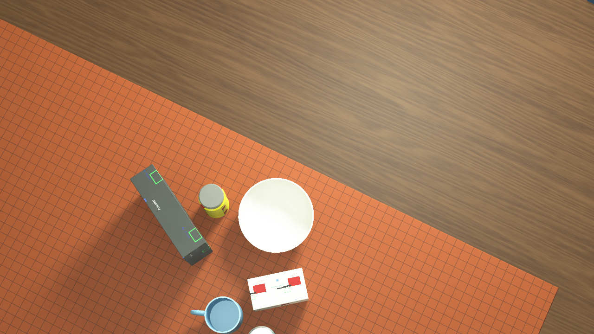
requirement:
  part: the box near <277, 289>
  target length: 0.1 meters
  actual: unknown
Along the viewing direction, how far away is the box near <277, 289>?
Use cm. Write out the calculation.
True size: about 12.4 cm
Opposite edges: (250, 295), (305, 284)
Apparent size = sqrt((305 - 250)^2 + (295 - 284)^2) = 56 px
Focal length: about 900 px
Distance from the camera = focal length * true size / apparent size = 900 * 12.4 / 56 = 199.3 cm
